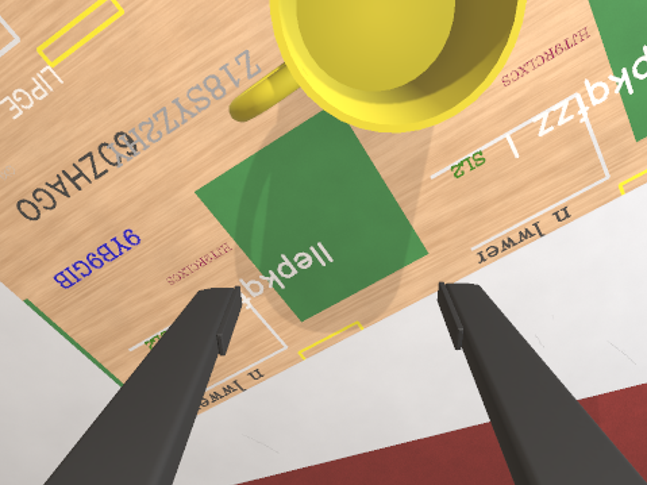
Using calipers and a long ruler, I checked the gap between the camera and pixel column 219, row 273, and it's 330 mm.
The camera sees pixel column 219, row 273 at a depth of 330 mm.
